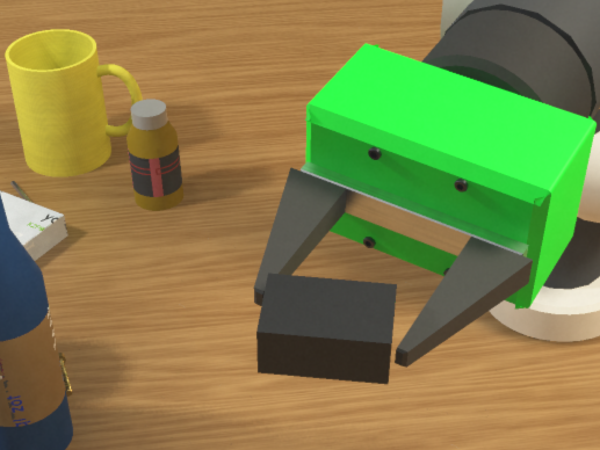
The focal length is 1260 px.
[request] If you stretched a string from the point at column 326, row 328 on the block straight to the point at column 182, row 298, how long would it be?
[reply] ~62.5 cm.
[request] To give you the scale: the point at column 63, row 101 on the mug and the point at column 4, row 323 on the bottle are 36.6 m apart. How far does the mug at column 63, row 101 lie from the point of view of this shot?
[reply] ~112.2 cm.
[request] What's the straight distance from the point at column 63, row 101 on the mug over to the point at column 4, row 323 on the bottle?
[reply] I think there's been a mix-up: it looks like 36.6 cm, not 36.6 m.
